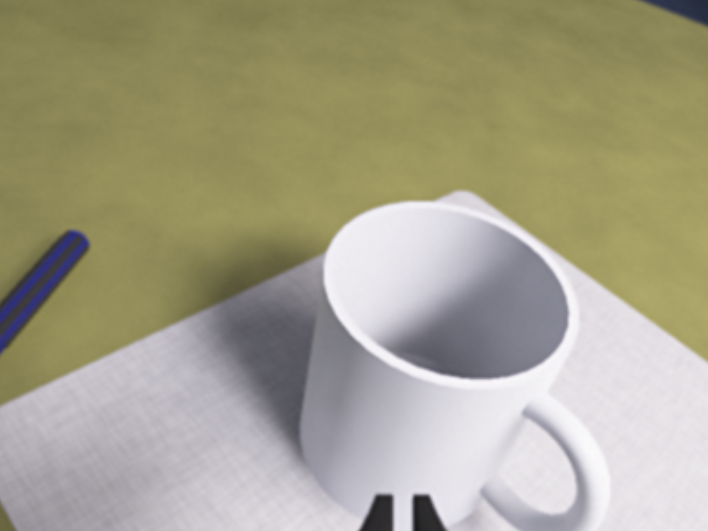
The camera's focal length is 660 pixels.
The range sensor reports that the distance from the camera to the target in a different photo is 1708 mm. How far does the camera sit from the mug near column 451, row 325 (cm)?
28.3
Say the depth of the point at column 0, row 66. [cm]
43.6
